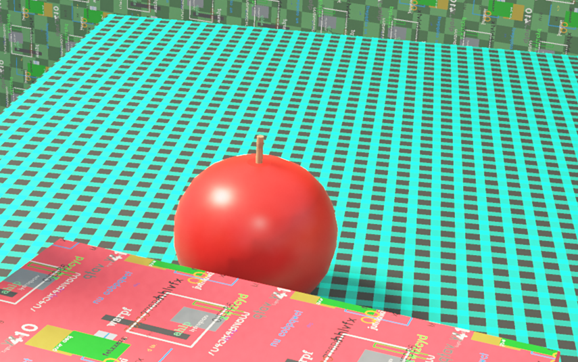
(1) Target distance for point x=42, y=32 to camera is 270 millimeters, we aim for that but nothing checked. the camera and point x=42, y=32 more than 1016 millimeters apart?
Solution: Yes
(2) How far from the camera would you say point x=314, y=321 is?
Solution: Around 350 millimeters
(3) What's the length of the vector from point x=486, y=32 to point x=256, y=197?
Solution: Around 2122 millimeters
